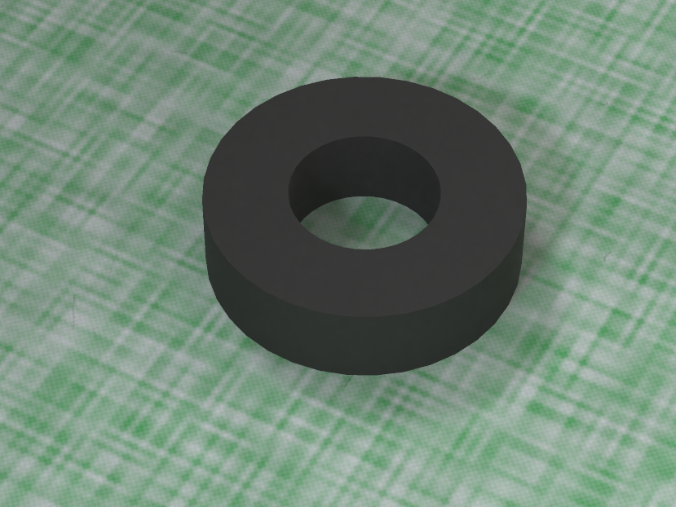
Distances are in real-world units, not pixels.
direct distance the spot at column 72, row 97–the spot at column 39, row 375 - 8 centimetres.
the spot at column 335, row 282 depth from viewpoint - 50 centimetres.
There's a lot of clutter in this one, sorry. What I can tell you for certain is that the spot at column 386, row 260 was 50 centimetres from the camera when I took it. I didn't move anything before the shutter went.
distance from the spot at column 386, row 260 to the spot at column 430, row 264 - 0.9 centimetres.
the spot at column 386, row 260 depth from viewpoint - 50 centimetres.
